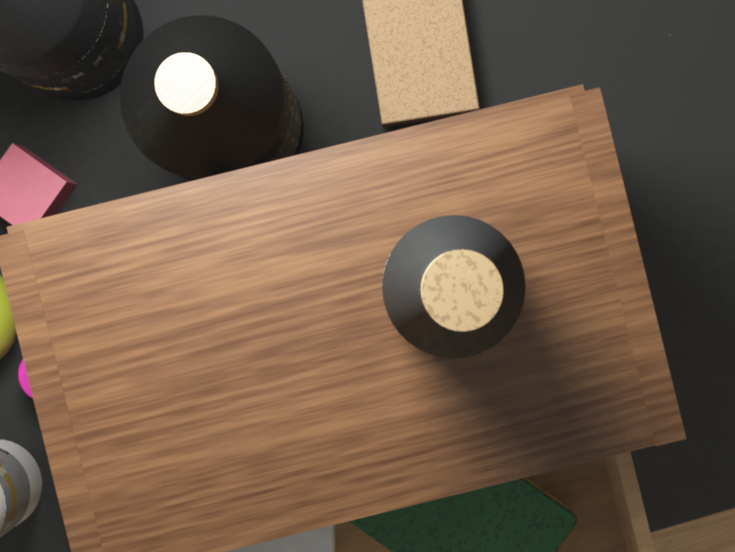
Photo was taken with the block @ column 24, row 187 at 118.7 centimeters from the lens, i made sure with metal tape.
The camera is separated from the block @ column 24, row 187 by 118.7 centimeters.
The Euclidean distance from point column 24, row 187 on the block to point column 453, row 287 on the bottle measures 57.1 centimeters.
